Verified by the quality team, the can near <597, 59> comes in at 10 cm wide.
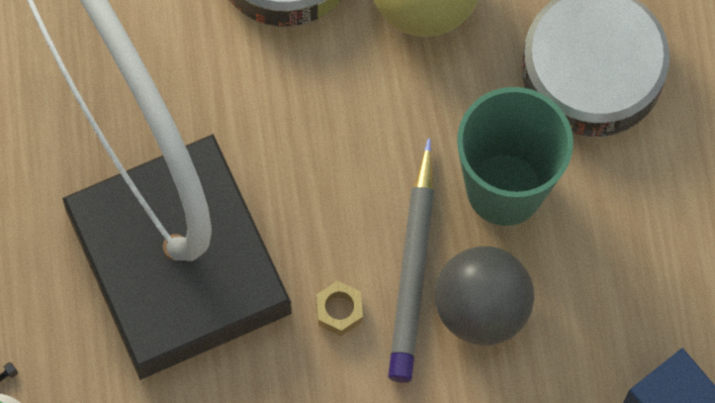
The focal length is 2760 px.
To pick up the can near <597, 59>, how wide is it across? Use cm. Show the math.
Physical size ≈ 10.0 cm (from the question)
So the width is 10.0 cm.
